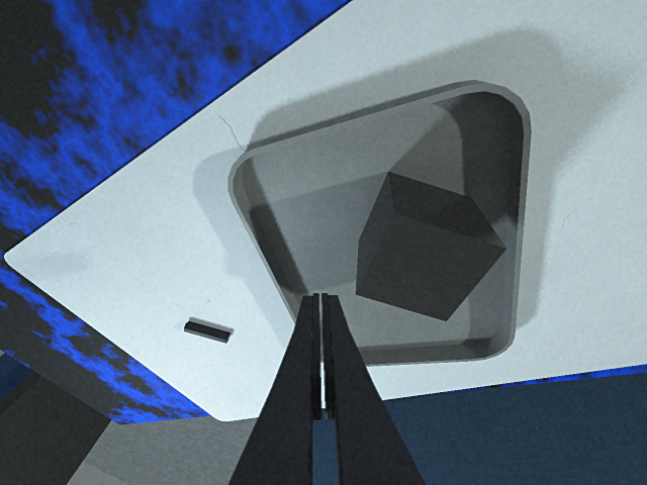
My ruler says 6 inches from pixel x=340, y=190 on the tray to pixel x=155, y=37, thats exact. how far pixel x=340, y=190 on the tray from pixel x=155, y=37 6 inches
